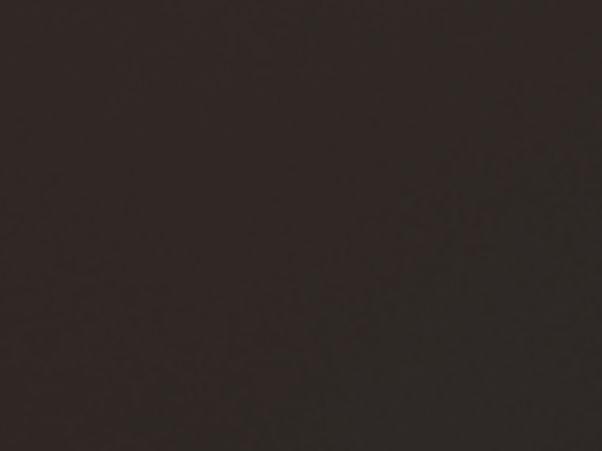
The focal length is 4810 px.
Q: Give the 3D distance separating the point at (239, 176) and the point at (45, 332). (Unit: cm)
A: 2.8 cm
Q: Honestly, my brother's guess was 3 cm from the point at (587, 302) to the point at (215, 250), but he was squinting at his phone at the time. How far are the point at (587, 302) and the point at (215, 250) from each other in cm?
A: 6.2 cm
